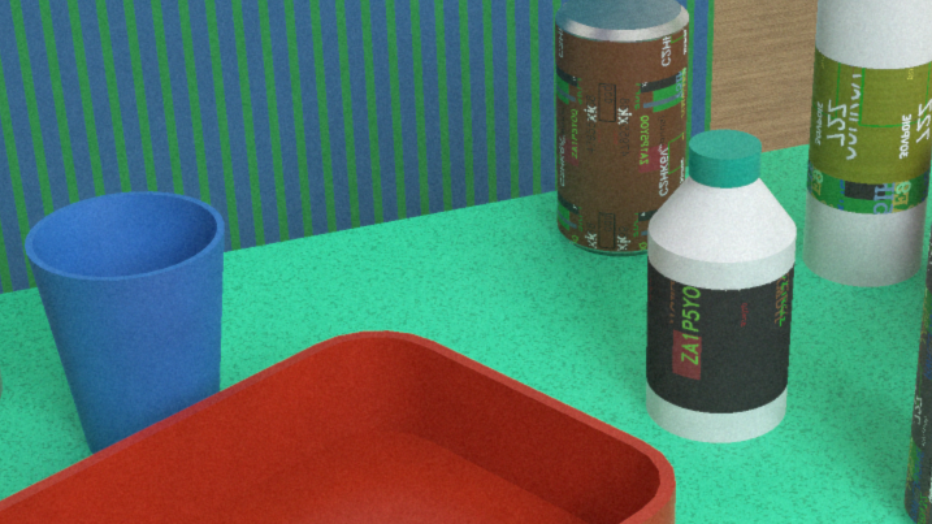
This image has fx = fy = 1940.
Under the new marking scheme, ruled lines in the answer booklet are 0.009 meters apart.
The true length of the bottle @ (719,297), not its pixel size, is 0.134 meters.
